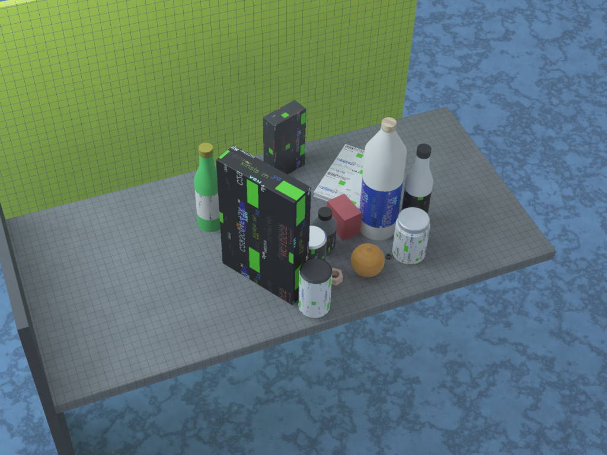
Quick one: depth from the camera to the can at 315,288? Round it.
Close to 1.9m.
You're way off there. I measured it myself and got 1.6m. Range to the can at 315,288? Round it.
No need to estimate: it's 1.6m.
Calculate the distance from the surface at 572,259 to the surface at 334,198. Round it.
1.1m
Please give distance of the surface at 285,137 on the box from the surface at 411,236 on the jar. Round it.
I get 0.3m.
